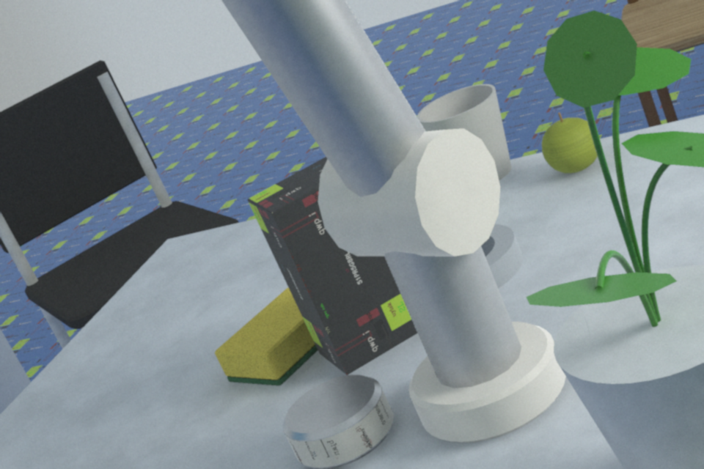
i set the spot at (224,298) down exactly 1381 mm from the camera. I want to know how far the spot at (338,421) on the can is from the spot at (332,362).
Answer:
The direct distance between the spot at (338,421) on the can and the spot at (332,362) works out to 170 mm.
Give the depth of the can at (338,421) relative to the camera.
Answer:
The camera is separated from the can at (338,421) by 961 mm.
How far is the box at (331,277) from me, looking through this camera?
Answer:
Seen from the camera, the box at (331,277) lies at a depth of 1077 mm.
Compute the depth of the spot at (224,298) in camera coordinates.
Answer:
The camera sees the spot at (224,298) at a depth of 1381 mm.
